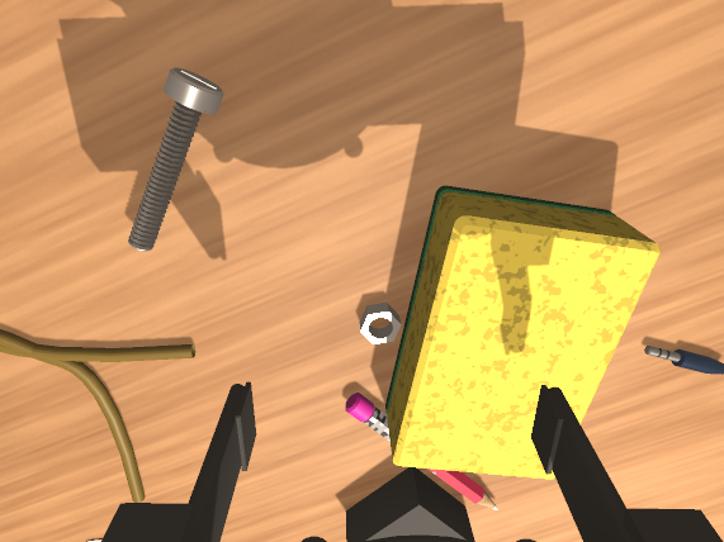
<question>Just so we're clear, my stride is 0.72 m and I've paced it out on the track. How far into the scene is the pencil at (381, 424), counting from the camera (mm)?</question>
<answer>around 200 mm</answer>
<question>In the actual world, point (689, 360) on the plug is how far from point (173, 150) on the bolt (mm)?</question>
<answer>around 198 mm</answer>
